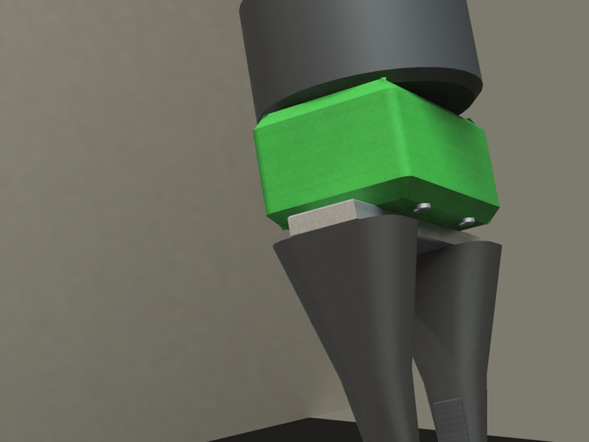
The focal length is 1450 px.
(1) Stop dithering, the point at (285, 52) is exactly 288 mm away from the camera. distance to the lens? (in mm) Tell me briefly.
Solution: 288 millimeters.
